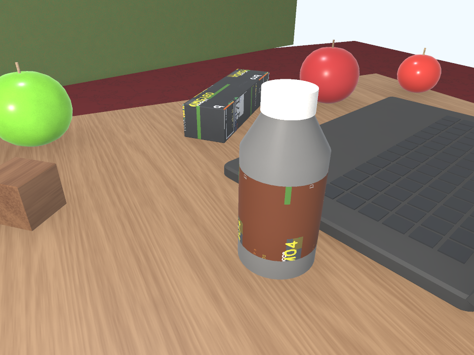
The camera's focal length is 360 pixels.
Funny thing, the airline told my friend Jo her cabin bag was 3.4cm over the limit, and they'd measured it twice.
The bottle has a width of 4.9cm.
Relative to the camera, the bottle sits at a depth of 19cm.
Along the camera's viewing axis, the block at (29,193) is 25.4cm out.
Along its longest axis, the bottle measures 11.9cm.
